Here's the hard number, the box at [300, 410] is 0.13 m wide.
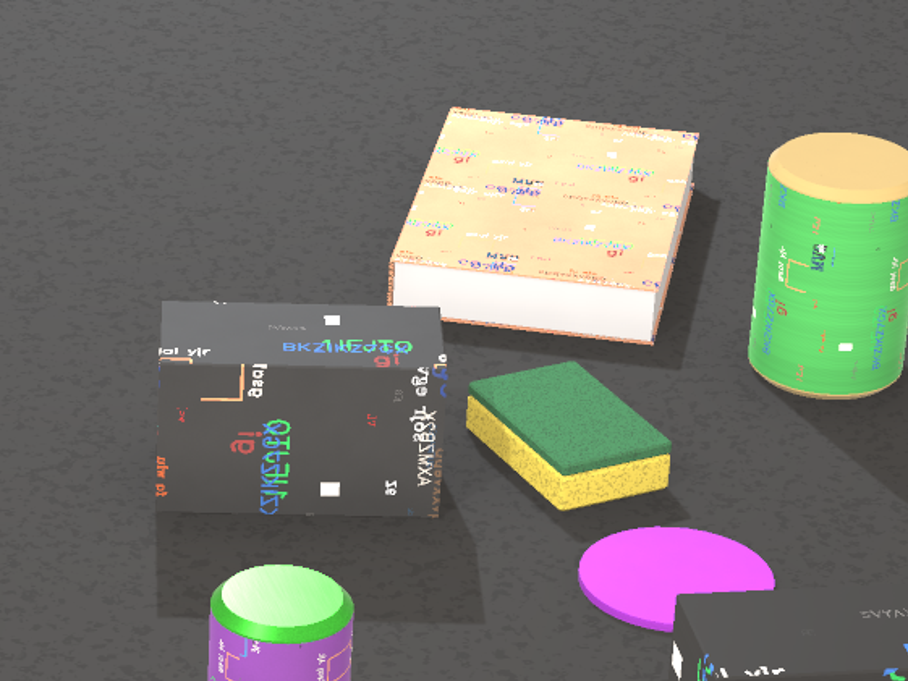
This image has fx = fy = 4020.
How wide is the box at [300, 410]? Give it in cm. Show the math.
Real size = 13.0 cm (given)
So the width is 13.0 cm.
